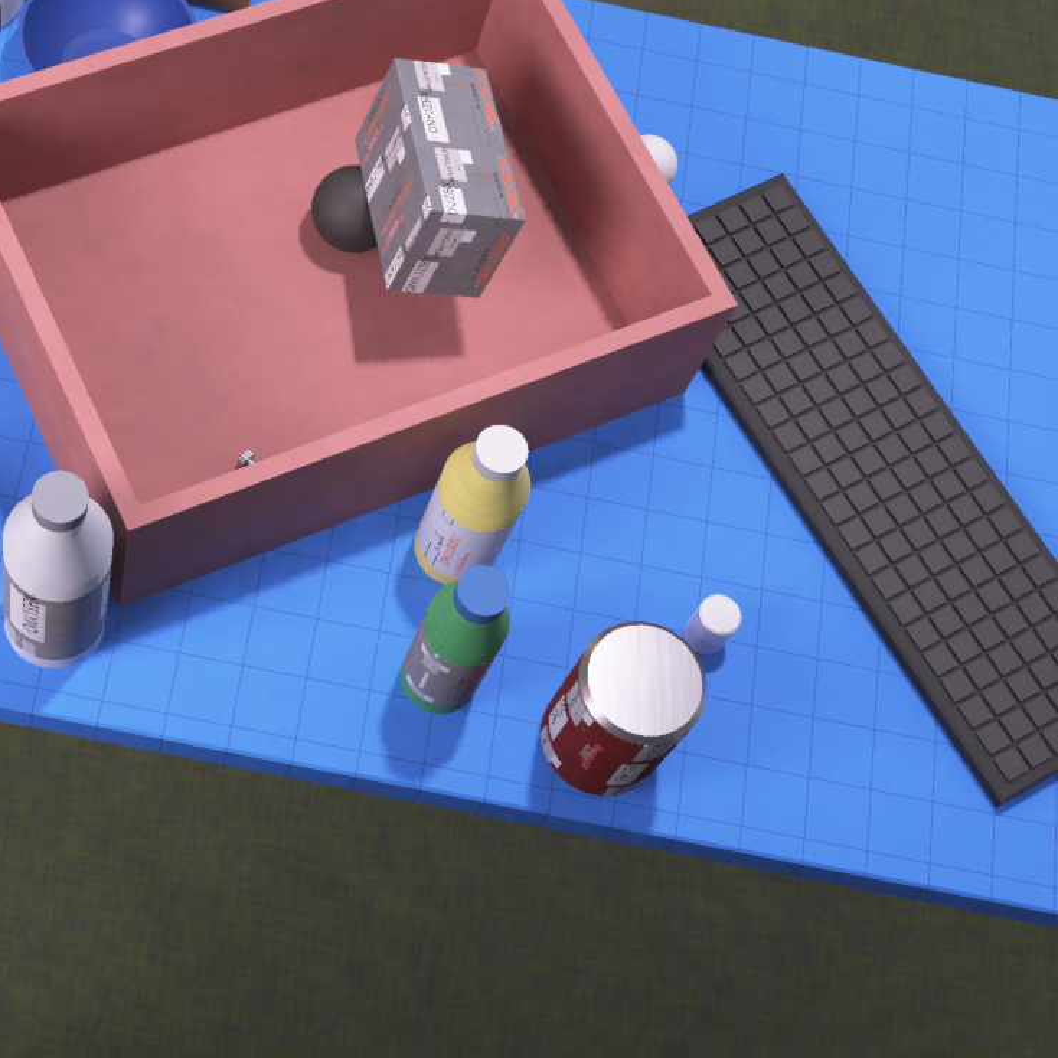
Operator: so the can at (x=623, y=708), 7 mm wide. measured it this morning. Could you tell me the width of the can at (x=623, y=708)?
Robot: About 7 cm, going by the photo. Is 7 mm a typo?
